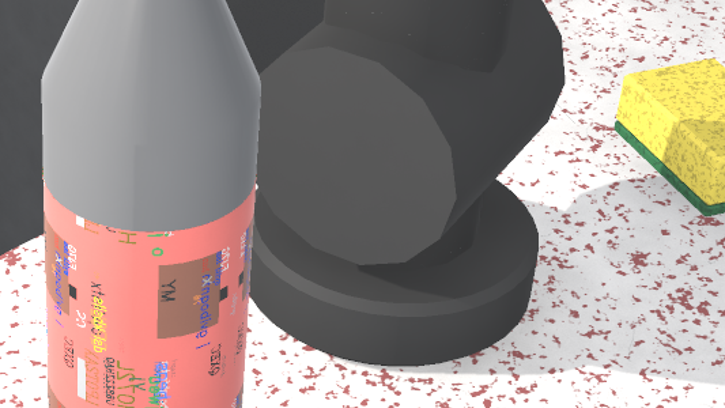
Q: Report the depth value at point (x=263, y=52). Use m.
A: 2.846 m.
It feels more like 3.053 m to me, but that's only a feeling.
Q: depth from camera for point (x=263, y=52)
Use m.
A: 2.846 m.
